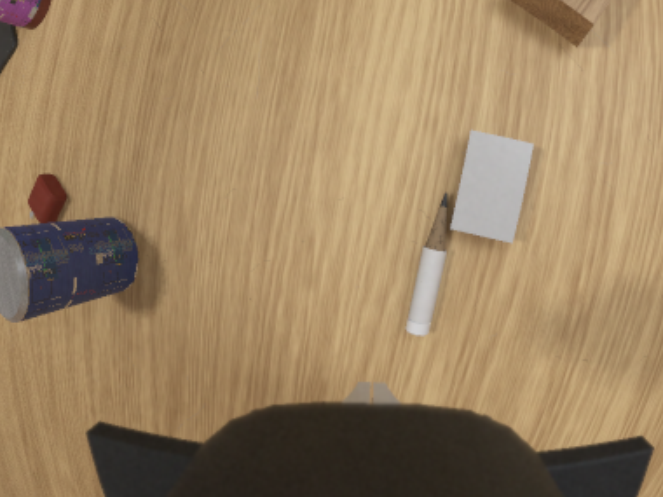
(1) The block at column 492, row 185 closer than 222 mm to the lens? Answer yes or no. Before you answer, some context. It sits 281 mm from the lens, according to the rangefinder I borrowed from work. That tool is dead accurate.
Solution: no
